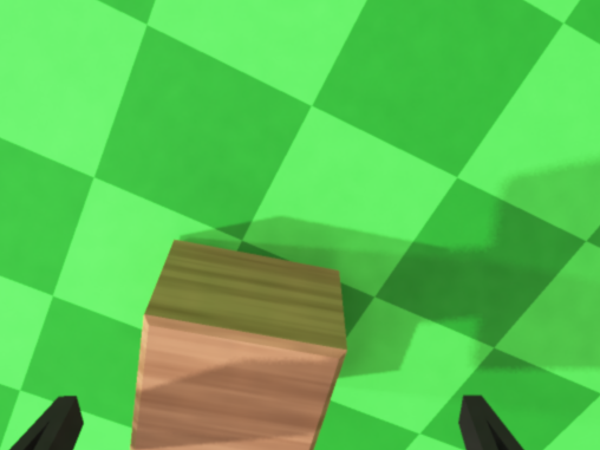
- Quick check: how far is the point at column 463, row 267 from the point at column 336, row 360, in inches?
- 2 inches
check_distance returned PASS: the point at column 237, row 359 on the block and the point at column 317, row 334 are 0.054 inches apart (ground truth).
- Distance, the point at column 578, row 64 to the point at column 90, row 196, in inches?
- 4.7 inches
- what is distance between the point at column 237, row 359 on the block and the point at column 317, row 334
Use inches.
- Roughly 0.7 inches. The 0.054 inches figure must have the wrong number or unit.
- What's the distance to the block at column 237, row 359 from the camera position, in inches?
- 4.8 inches
